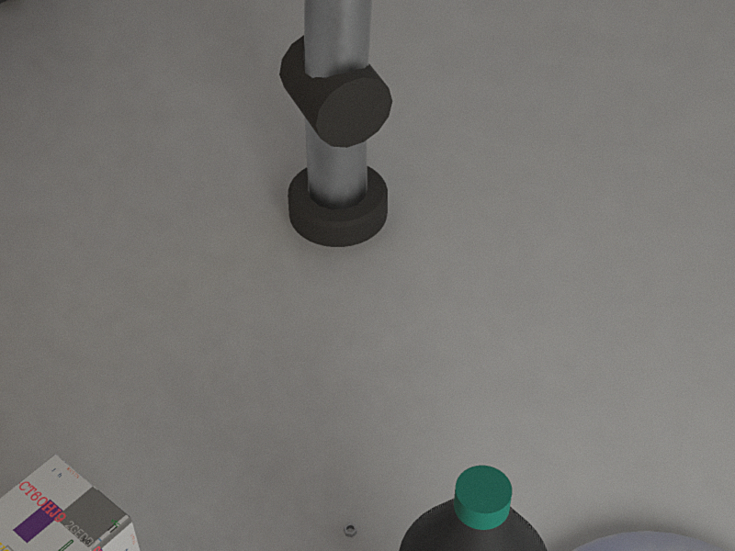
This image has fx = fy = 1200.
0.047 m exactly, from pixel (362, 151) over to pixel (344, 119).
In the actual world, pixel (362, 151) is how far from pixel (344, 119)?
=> 0.047 m
